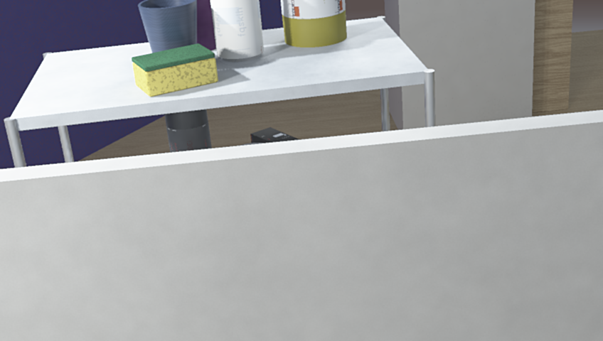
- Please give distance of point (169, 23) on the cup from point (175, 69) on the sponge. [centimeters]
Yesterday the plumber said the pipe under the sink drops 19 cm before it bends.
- About 8.3 cm.
